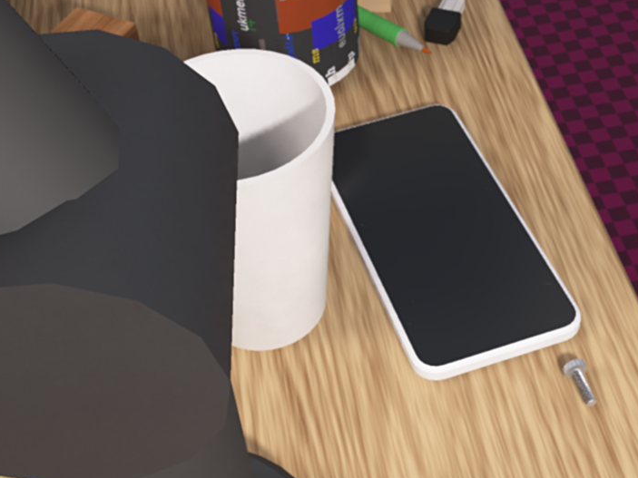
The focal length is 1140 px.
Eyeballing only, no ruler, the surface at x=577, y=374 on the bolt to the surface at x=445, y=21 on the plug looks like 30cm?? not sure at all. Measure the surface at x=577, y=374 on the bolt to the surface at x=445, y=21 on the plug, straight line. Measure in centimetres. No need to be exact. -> 24cm
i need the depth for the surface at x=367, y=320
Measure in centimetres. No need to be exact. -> 49cm
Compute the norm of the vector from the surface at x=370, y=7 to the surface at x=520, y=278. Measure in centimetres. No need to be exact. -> 22cm
